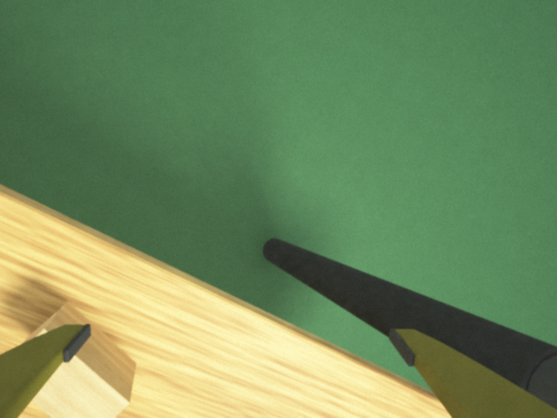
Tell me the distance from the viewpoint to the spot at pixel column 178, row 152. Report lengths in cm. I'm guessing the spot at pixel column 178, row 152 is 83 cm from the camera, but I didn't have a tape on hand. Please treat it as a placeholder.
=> 109.3
